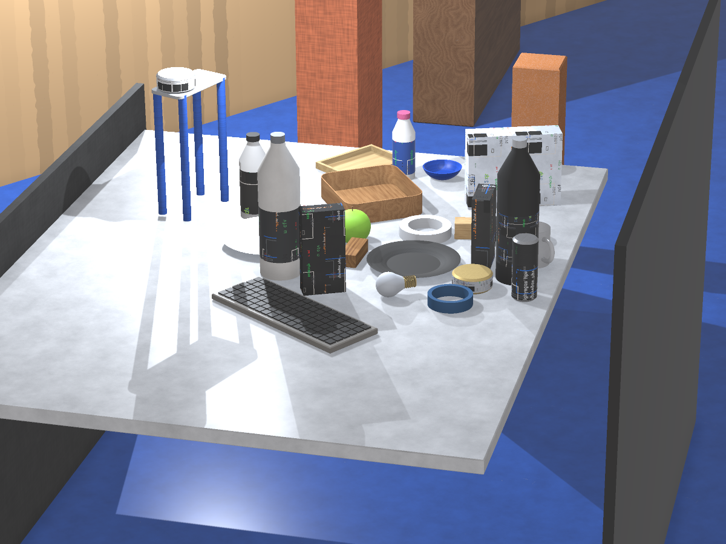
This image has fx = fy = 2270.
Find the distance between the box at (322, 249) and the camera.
4.65 m
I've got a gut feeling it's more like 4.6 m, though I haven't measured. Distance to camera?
4.65 m
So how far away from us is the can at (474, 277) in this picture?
4.68 m
